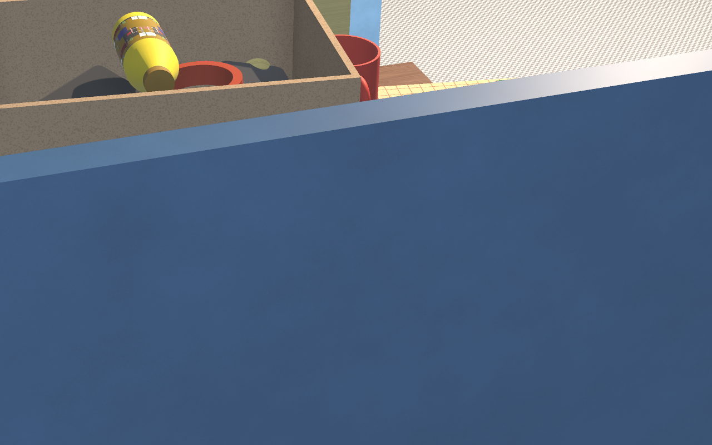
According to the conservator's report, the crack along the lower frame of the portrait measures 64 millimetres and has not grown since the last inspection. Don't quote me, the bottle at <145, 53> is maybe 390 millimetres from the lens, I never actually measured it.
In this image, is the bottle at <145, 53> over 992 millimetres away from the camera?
Yes.
